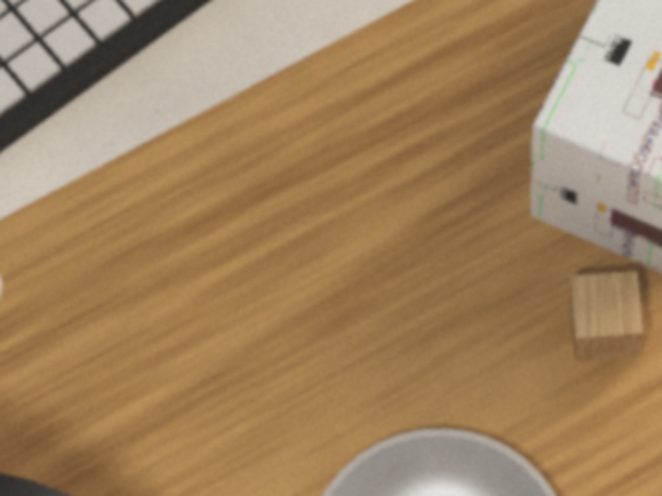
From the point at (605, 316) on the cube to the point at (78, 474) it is 0.23 metres.
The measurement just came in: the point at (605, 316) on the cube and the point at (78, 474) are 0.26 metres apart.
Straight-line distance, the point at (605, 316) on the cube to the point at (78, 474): 0.26 metres.
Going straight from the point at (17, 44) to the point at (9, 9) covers 0.02 metres.
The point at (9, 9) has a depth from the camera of 1.68 metres.
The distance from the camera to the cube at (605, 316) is 1.58 metres.
